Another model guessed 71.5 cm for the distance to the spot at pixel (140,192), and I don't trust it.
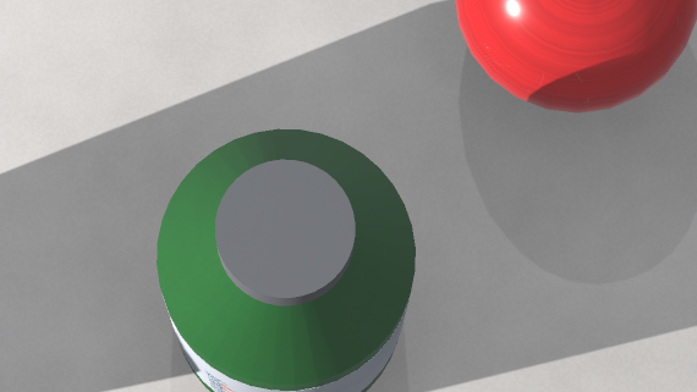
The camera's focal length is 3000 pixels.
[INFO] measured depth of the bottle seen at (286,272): 63.7 cm
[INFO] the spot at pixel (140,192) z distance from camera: 77.4 cm
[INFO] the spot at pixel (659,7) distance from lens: 73.2 cm
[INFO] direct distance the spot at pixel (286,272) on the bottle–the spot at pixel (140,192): 14.3 cm
